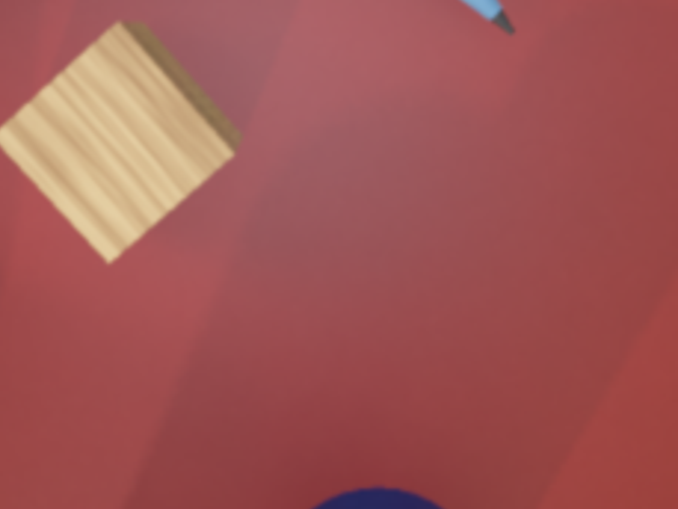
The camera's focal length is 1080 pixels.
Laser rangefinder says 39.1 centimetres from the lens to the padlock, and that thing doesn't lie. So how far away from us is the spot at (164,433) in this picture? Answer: About 25 centimetres.
